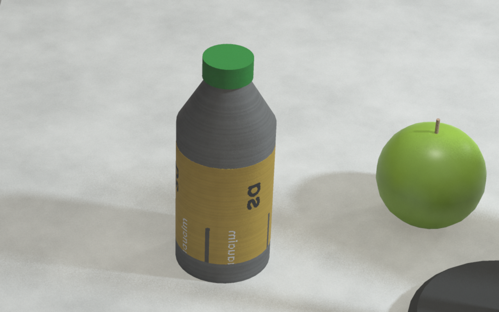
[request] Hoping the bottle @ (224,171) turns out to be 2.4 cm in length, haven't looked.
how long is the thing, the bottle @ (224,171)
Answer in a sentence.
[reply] The overall length of the bottle @ (224,171) works out to 15.1 cm.
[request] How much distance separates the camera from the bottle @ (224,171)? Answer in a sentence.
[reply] The bottle @ (224,171) is at a depth of 81.2 cm.
